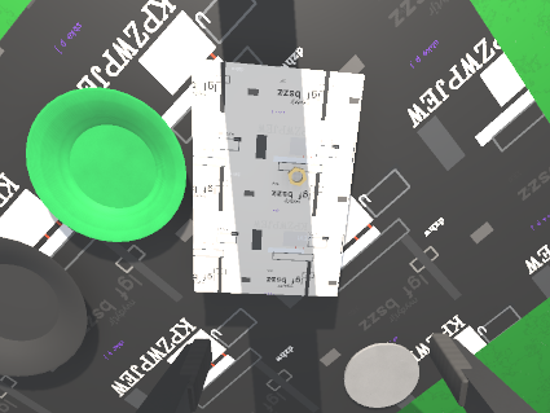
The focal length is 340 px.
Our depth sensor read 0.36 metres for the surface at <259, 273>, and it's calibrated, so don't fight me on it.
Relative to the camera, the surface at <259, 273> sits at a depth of 0.36 metres.
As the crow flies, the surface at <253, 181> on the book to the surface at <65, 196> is 0.193 metres.
